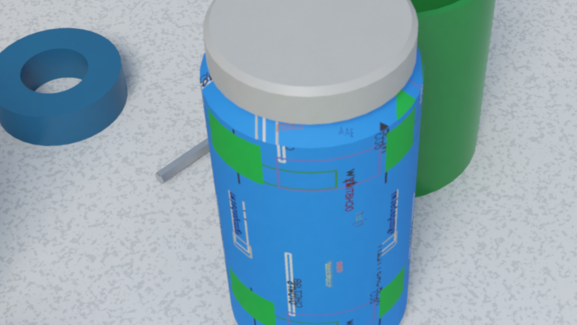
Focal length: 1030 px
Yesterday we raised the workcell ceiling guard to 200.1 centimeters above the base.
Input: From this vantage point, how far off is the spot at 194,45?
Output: about 53.2 centimeters
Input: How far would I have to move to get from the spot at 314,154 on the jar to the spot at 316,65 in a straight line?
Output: about 2.7 centimeters
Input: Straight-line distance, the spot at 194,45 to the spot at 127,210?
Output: about 11.2 centimeters
